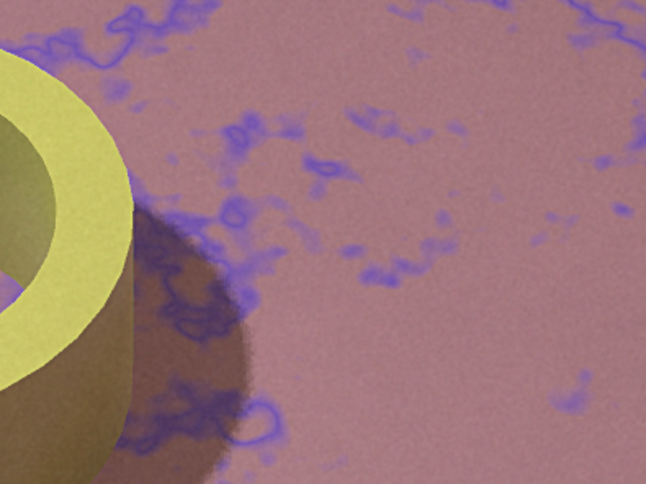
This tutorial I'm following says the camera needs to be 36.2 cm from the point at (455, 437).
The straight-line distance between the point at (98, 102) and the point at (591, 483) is 14.6 cm.
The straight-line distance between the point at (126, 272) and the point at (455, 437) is 7.9 cm.
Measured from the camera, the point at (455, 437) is 62.2 cm away.
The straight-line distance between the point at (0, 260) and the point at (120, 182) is 5.5 cm.
